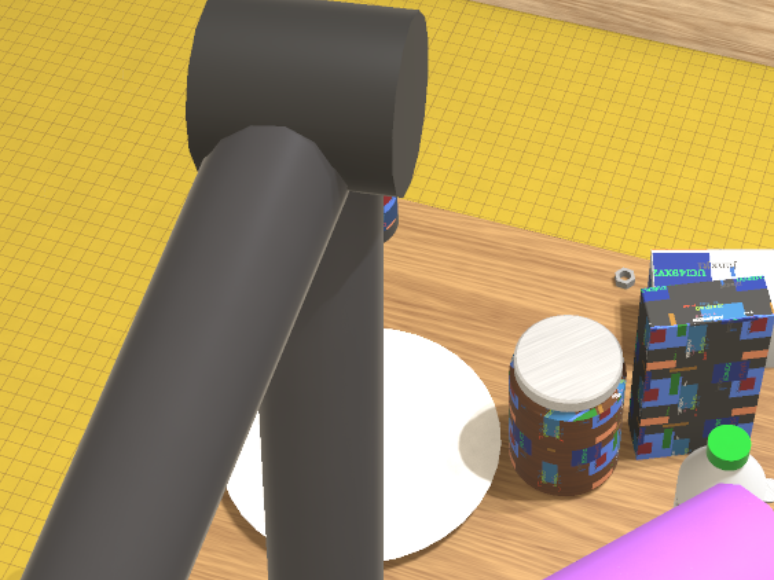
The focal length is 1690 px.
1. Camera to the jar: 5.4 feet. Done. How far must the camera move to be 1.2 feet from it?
4.2 feet
